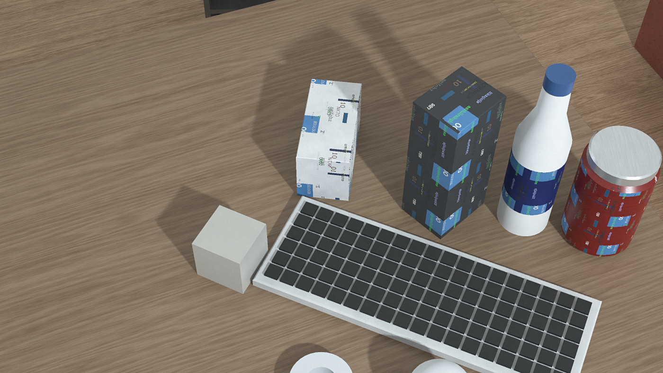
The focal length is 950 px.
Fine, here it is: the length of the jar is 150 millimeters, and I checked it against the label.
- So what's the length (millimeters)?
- 150 mm
